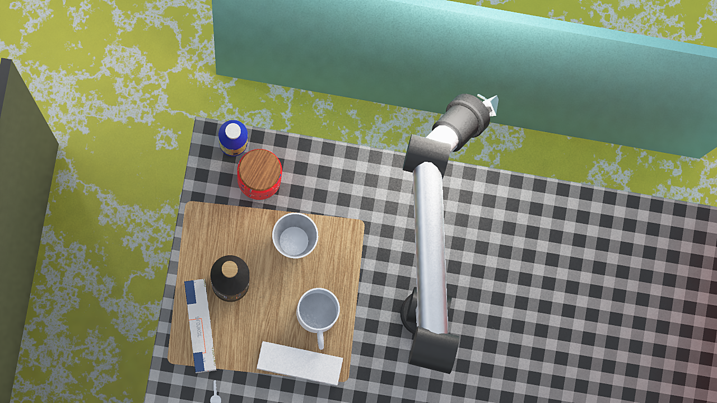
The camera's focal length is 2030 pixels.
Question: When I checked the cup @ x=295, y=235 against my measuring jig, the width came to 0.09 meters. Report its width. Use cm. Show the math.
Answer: Physical size ≈ 9.0 cm, as given
No estimate is needed, so the answer is 9.0 cm.
